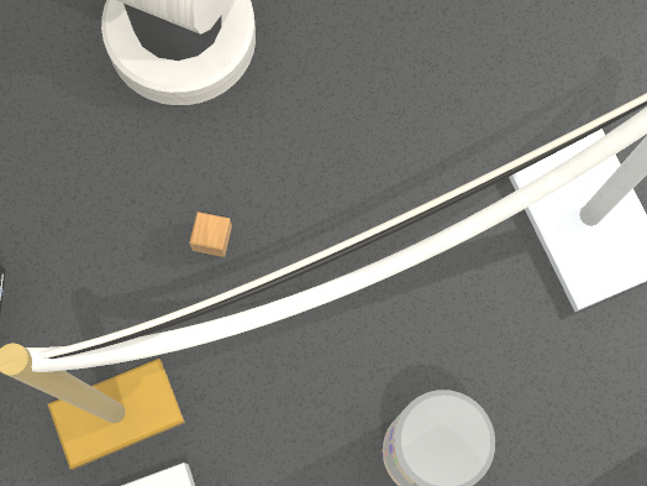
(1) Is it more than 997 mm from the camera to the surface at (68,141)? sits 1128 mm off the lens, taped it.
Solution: Yes.
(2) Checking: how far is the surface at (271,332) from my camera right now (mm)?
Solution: 1077
